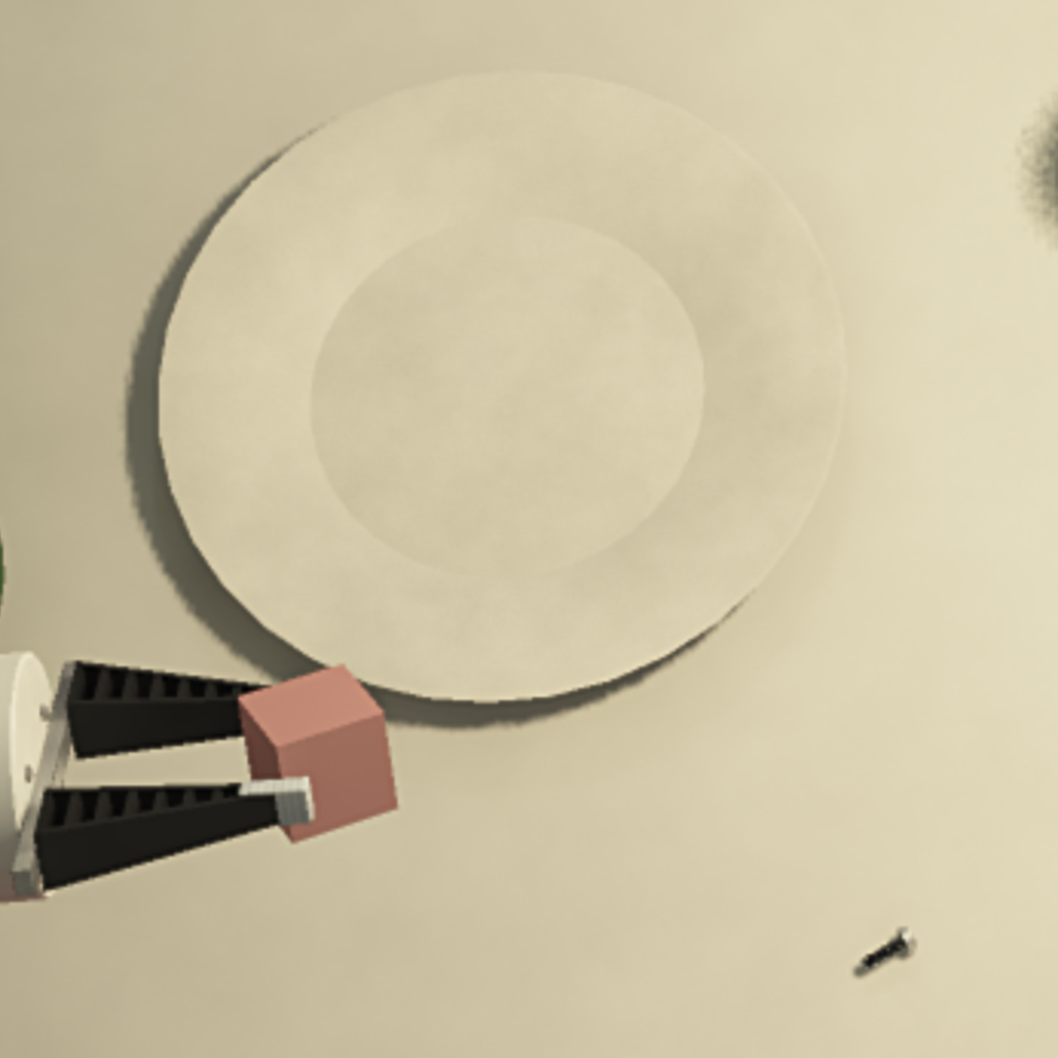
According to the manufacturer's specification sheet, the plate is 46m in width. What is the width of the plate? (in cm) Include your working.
46m can't be right, so I'll go by the picture.
Depth ≈ 201.8 cm
Edges: (187, 526), (815, 246)
Apparent size = √((815 − 187)² + (526 − 246)²) = 688 px
Focal length ≈ 5380 px
Actual size = depth × apparent size / focal length = 201.8 × 688 / 5380 = 25.8 cm
